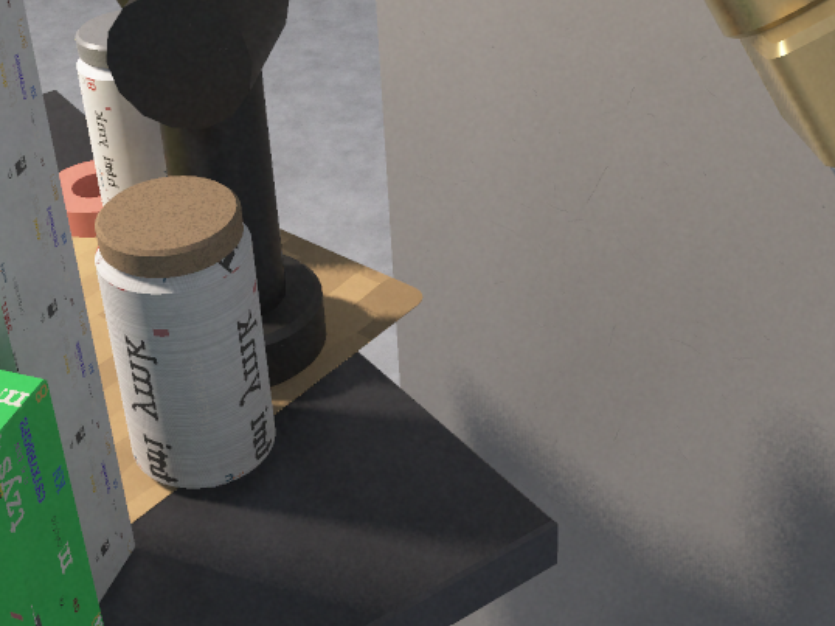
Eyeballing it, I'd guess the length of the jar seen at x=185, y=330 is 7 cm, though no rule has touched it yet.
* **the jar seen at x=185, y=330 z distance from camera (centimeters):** 60
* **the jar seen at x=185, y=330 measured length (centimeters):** 15
